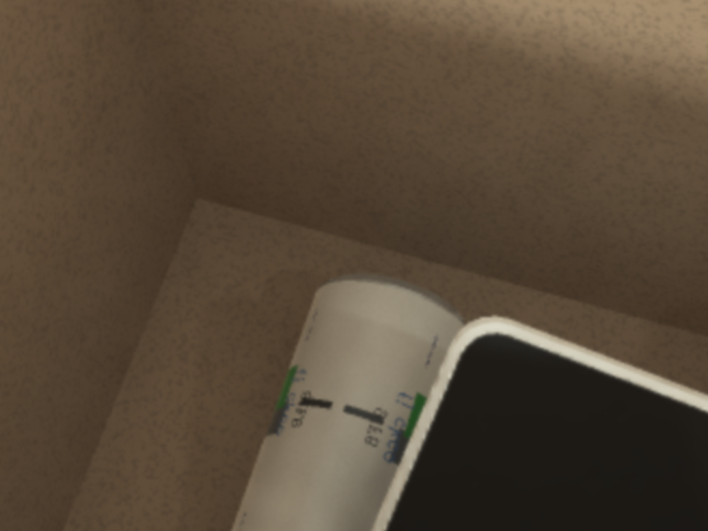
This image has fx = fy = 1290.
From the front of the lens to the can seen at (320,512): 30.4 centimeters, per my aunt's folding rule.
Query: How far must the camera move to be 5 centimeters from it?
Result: 25.4 centimeters
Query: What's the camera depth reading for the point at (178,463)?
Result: 35.6 centimeters
